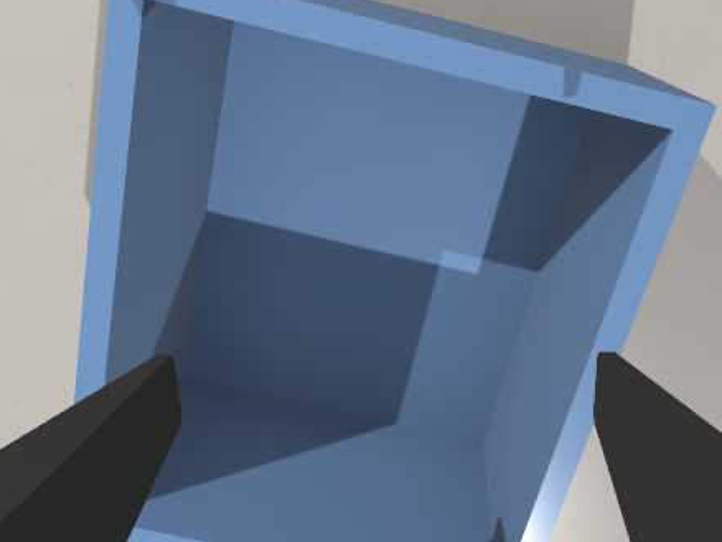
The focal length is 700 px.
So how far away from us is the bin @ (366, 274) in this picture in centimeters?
26.6 cm.
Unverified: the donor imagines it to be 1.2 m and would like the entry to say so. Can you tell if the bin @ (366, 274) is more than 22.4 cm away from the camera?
Yes.
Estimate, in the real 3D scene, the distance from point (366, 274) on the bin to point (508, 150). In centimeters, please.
7 cm.
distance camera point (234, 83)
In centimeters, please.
24.2 cm.
